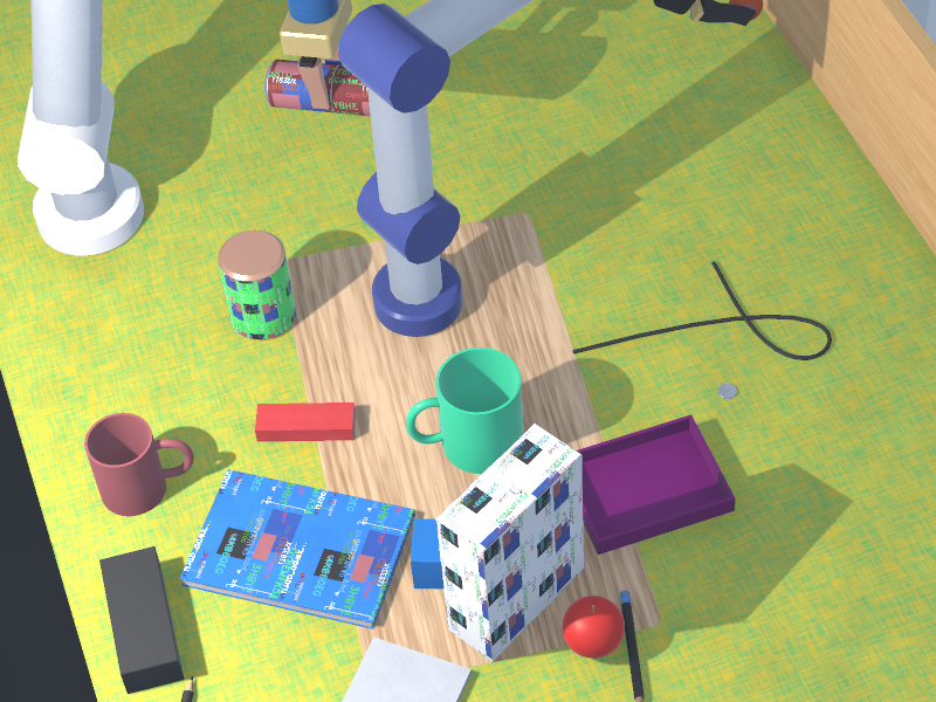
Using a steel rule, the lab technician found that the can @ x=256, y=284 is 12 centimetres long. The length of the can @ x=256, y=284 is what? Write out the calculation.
Real size ≈ 12.0 cm (your figure)
So the length is 12.0 cm.
